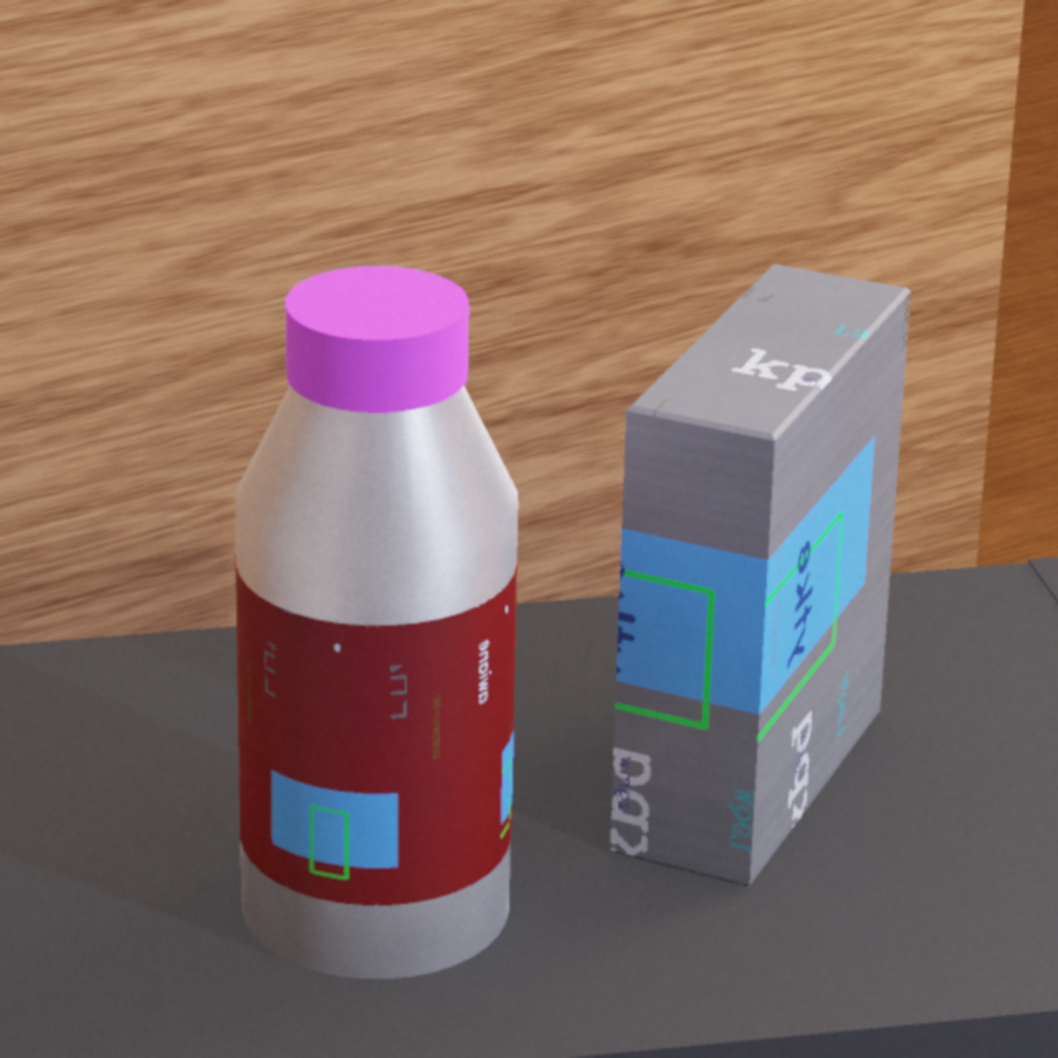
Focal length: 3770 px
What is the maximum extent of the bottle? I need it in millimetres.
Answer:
123
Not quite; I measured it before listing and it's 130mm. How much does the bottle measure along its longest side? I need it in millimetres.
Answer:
130
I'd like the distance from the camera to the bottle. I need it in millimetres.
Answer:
657
